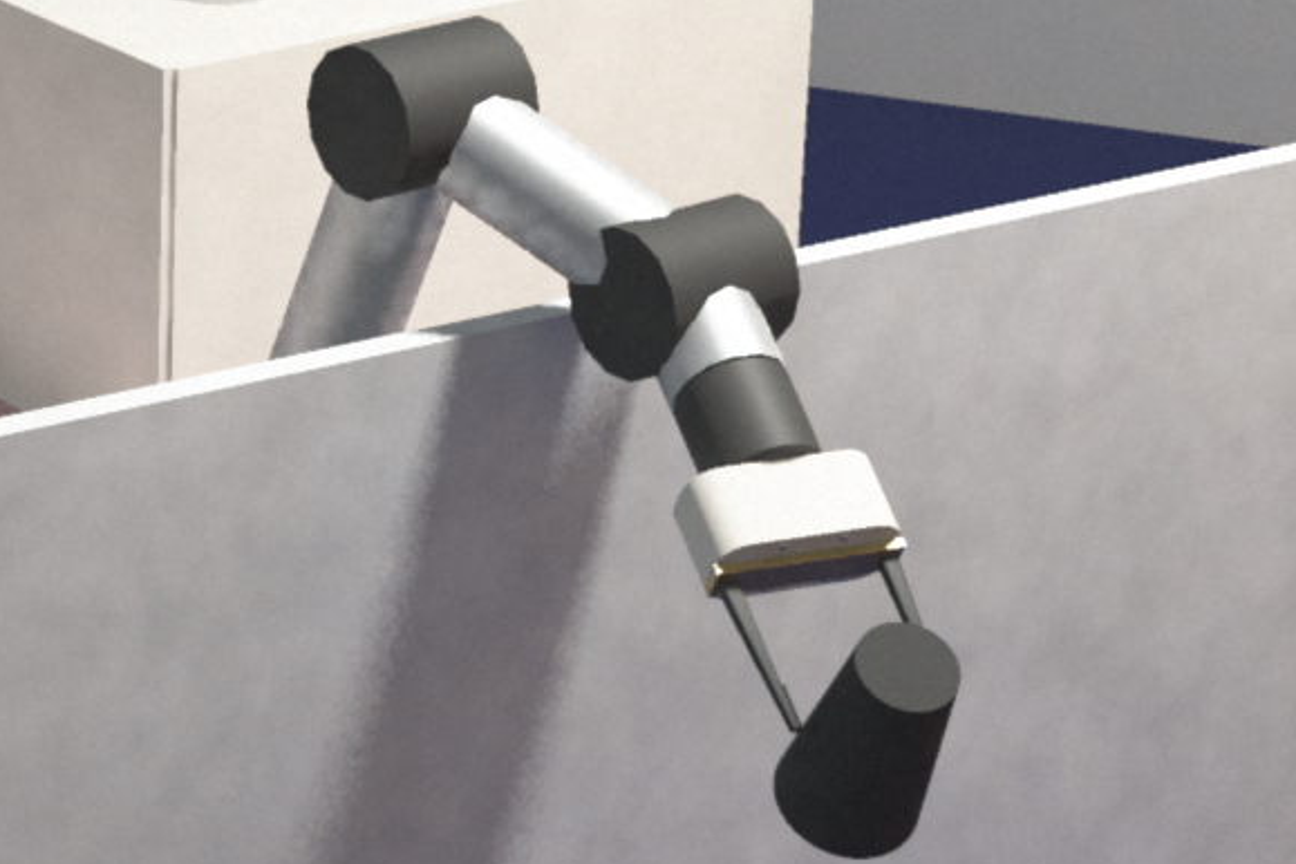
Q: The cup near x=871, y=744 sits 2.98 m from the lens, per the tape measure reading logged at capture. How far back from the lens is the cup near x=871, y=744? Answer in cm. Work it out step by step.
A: Depth = 298.0 cm (from the question)
No estimate is needed, so the answer is 298.0 cm.
